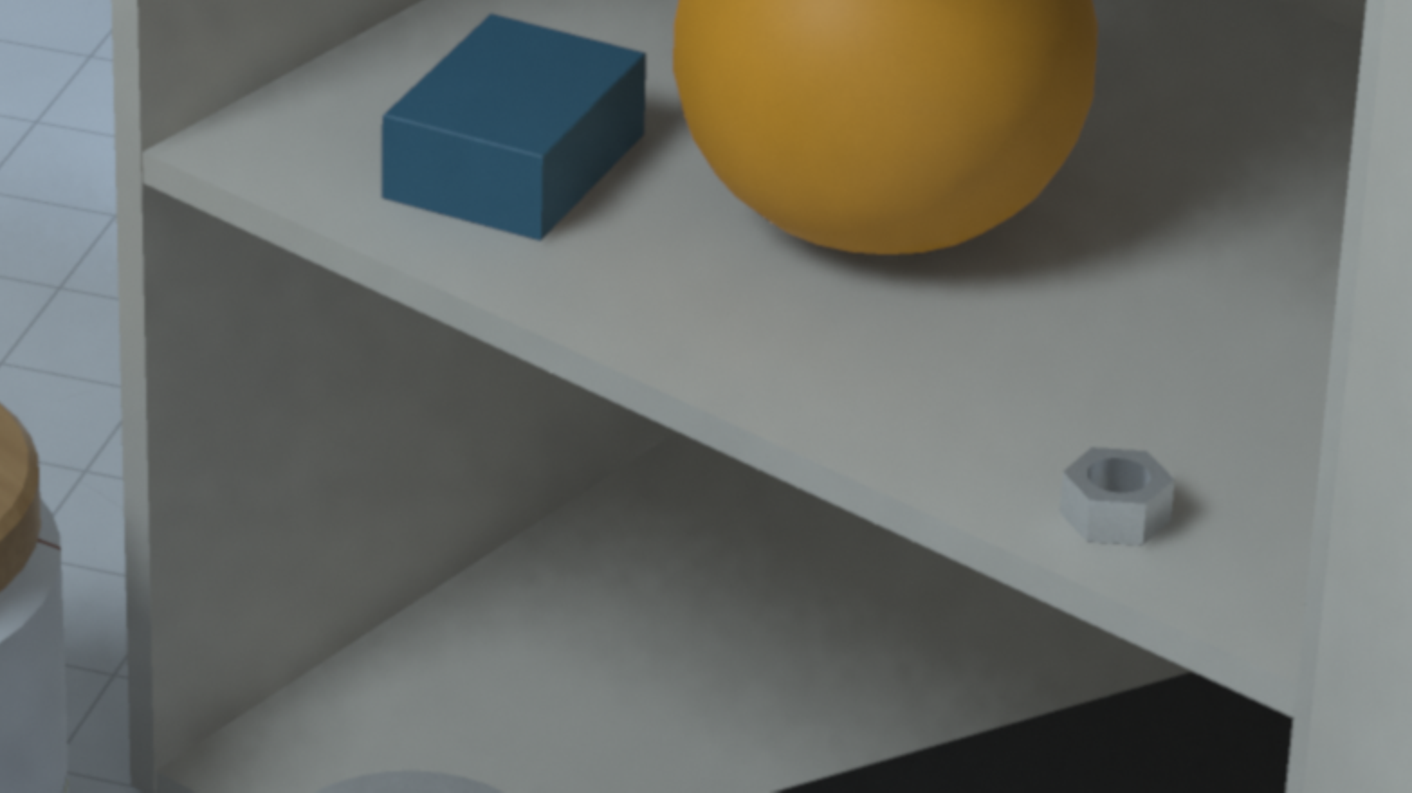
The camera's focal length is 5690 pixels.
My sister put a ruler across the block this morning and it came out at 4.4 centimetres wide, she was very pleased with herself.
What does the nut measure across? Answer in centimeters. 1.8
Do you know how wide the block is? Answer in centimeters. 4.4
